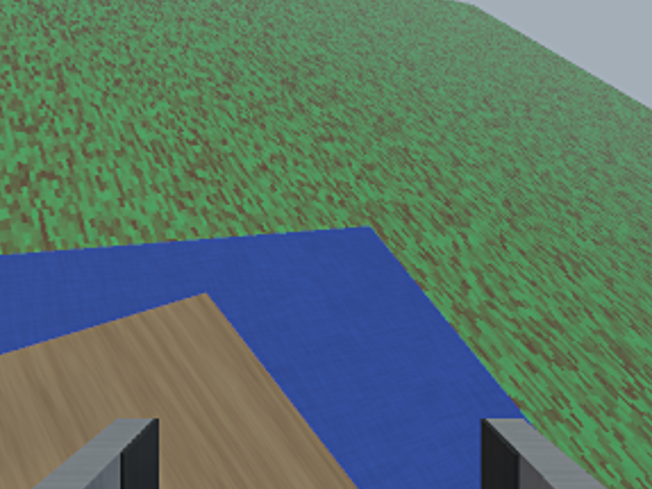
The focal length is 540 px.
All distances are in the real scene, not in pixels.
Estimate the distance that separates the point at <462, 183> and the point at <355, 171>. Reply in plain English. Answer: In the real scene, the point at <462, 183> and the point at <355, 171> are separated by 49.3 cm, point to point.
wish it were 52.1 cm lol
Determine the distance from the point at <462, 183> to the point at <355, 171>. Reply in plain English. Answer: The straight-line distance between the point at <462, 183> and the point at <355, 171> is 49.3 cm.
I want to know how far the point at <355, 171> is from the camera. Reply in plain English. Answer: Relative to the camera, the point at <355, 171> sits at a depth of 204.9 cm.
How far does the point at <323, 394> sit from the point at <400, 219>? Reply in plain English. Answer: As the crow flies, the point at <400, 219> to the point at <323, 394> is 155.1 cm.
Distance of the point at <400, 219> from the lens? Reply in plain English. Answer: The camera is separated from the point at <400, 219> by 187.1 cm.
